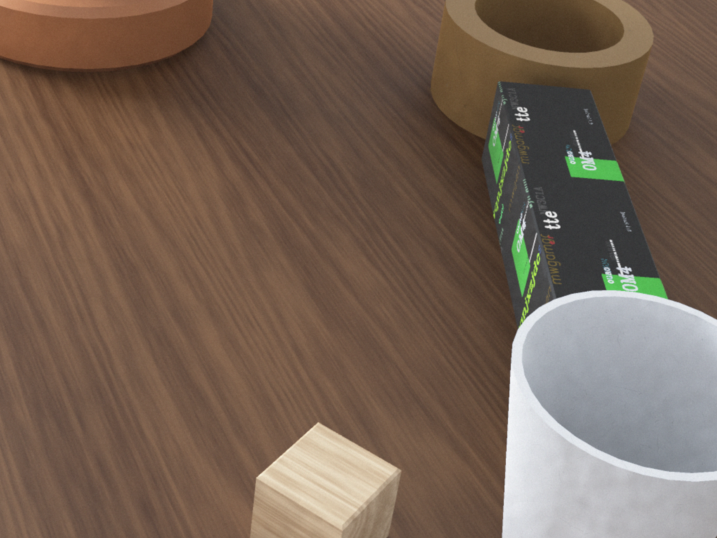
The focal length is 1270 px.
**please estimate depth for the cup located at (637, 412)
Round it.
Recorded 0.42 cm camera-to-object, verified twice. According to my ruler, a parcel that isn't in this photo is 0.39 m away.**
Roughly 0.42 m. The 0.42 cm figure must have the wrong number or unit.

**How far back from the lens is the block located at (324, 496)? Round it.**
~0.38 m

